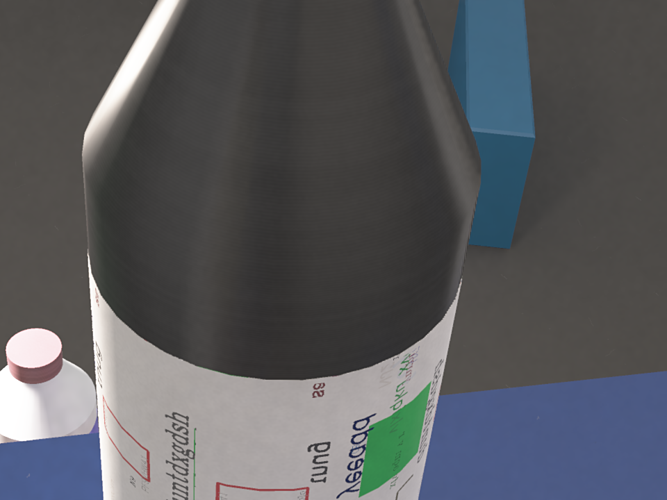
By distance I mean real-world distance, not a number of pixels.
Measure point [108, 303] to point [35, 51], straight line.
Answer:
2187 mm
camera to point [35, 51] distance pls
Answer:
2309 mm
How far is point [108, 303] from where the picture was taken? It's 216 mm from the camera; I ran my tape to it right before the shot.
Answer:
216 mm
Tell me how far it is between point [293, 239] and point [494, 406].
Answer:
207 mm
